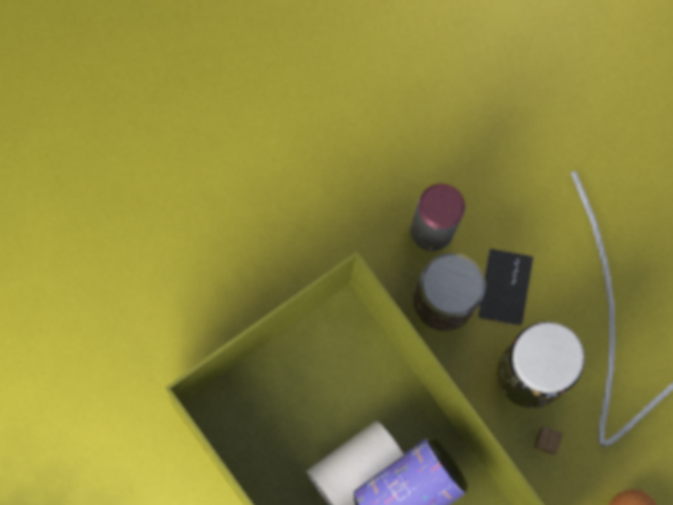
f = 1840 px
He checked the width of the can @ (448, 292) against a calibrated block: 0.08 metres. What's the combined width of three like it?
0.24 metres
